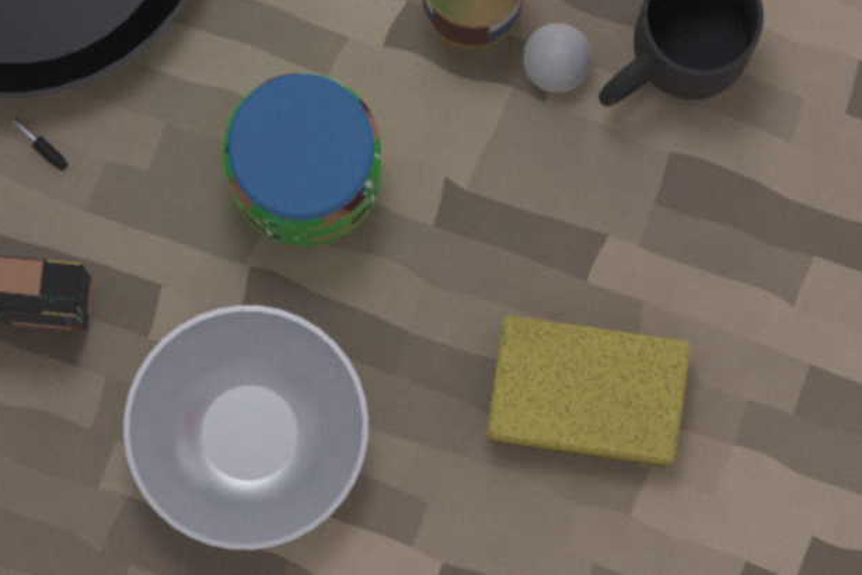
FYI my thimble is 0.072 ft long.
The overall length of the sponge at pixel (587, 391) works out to 0.3 ft.
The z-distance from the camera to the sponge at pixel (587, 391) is 7.5 ft.
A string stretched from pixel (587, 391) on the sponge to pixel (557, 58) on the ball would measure 0.6 ft.
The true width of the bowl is 0.4 ft.
